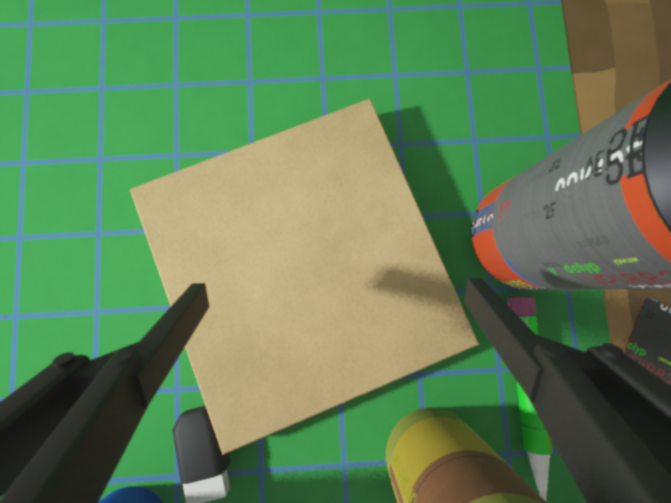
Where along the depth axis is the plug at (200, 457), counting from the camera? 17.6 cm
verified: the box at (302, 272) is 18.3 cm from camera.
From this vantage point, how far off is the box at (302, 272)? 18.3 cm
